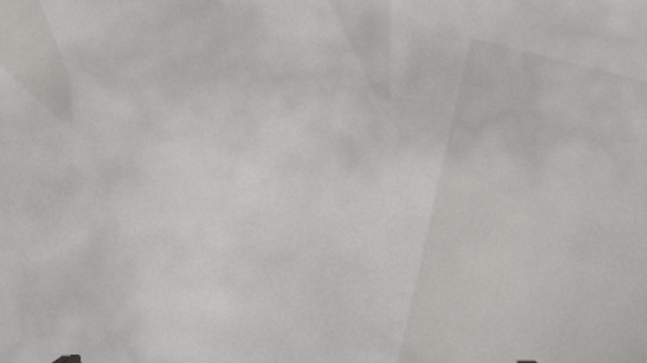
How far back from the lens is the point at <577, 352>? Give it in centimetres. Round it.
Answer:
About 17 cm from the camera.
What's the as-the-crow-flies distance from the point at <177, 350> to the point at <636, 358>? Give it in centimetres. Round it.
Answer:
Just about 13 cm.
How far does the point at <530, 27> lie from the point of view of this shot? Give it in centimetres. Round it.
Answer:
Looks like 17 cm.
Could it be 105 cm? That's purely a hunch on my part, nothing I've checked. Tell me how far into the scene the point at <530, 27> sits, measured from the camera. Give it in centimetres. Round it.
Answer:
It's roughly 17 cm from the lens.
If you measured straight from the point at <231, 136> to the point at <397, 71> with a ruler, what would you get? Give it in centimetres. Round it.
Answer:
approx 5 cm
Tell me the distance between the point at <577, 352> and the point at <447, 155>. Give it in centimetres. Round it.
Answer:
About 7 cm, straight-line.
